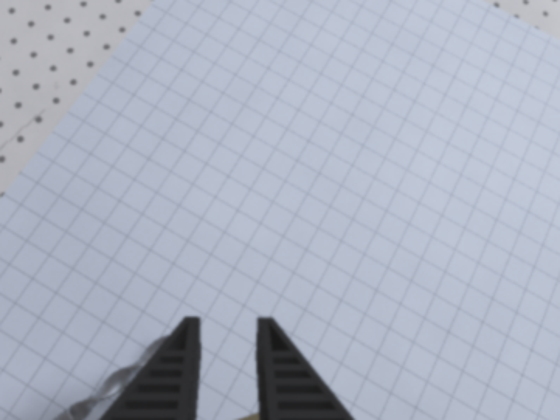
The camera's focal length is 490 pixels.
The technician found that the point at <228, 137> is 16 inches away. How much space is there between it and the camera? 16 inches
